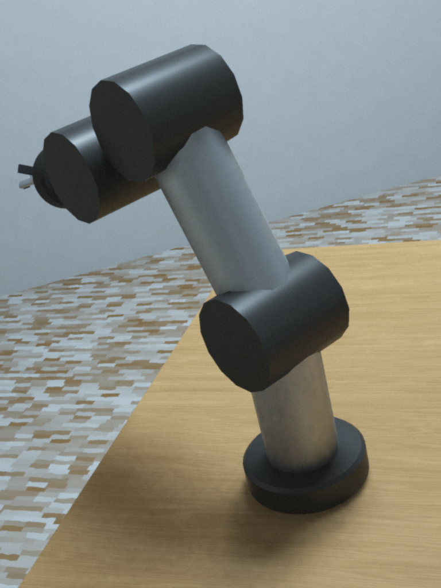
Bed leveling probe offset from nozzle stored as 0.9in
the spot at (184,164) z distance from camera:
33.9in
